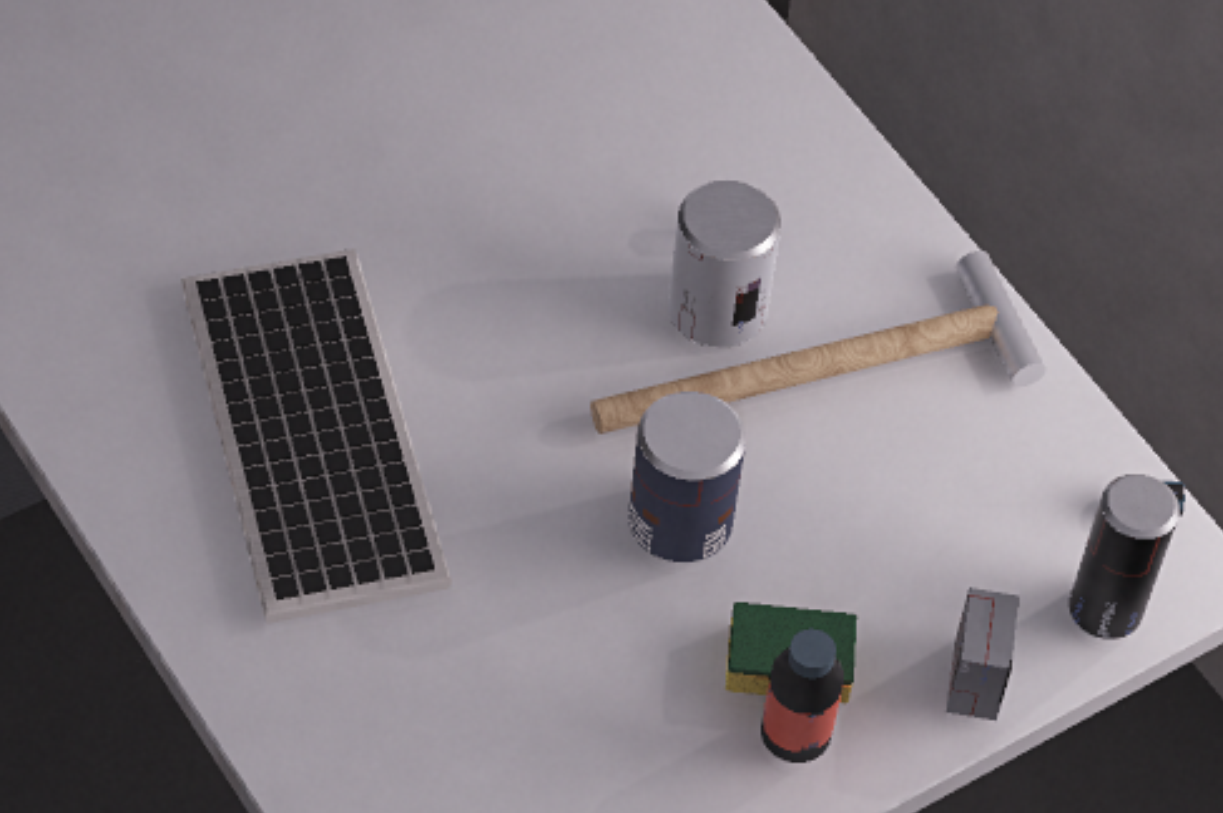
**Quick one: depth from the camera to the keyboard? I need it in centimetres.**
About 229 centimetres.

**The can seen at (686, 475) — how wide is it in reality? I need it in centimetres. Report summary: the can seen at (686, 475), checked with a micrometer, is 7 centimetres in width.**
7 centimetres.

